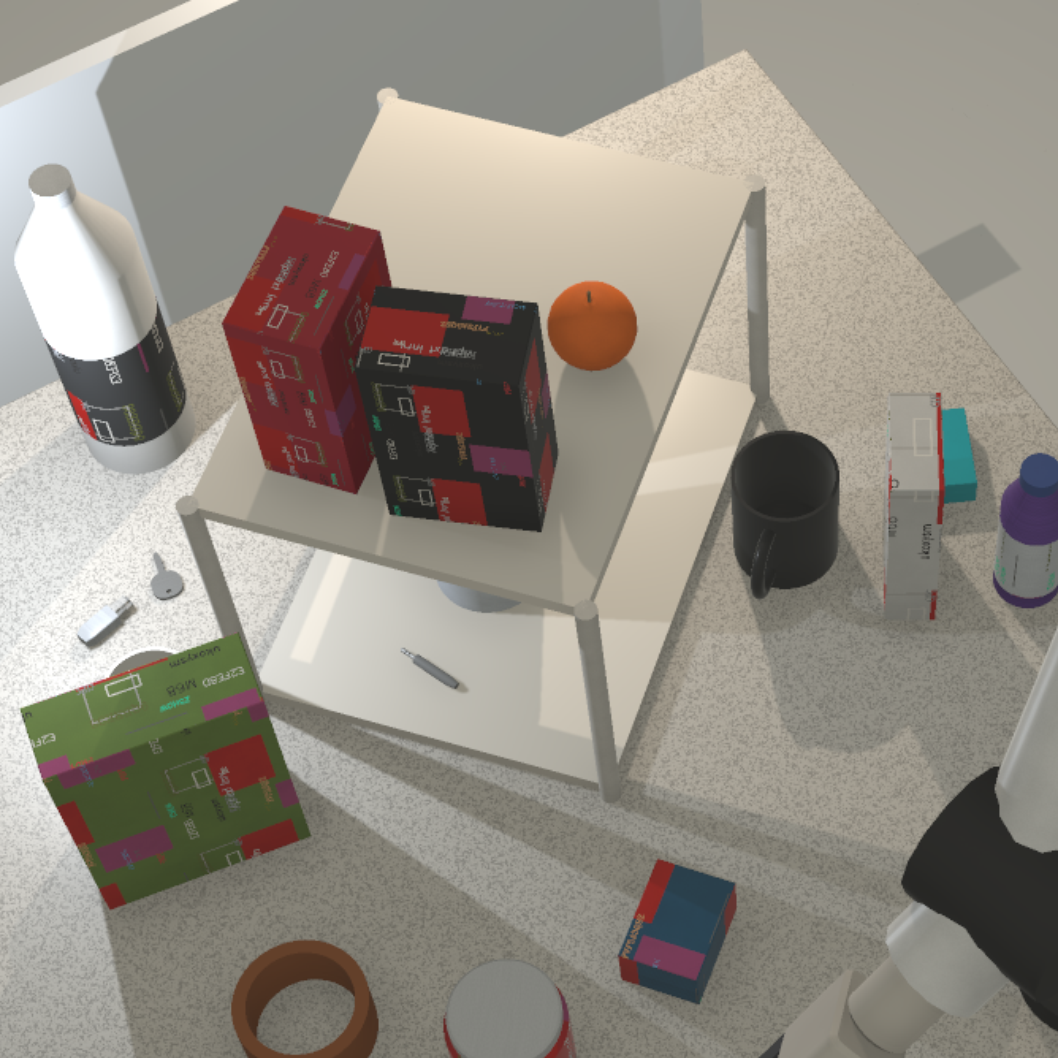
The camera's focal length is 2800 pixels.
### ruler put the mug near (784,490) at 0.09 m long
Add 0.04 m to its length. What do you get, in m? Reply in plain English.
It works out to 0.13 m.

